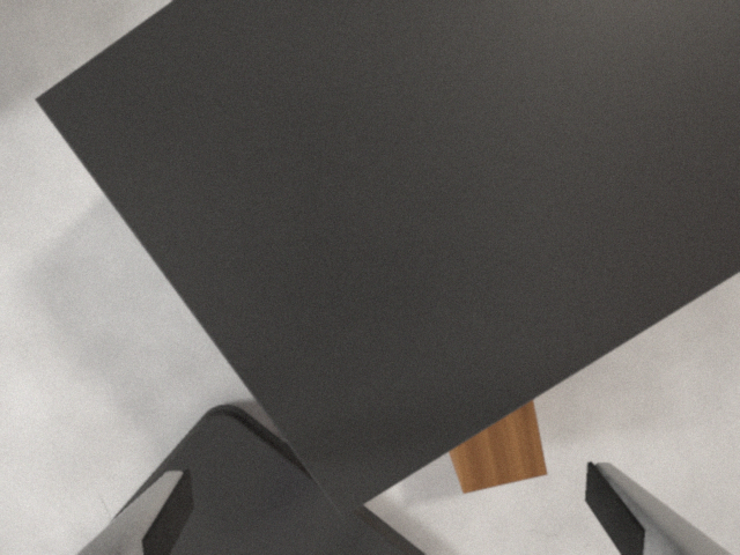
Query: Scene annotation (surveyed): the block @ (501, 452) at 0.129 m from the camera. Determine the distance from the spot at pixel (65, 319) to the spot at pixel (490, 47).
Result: About 0.129 m
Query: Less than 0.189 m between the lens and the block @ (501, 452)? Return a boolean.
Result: True
